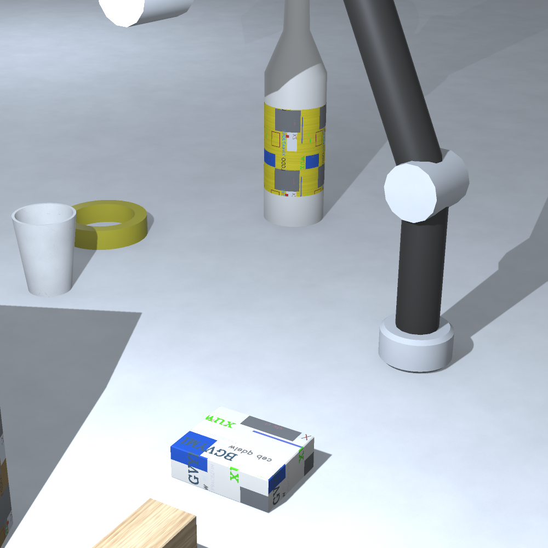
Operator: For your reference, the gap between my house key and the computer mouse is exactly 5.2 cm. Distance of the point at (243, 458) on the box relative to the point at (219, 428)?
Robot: Around 4.7 cm, point to point.
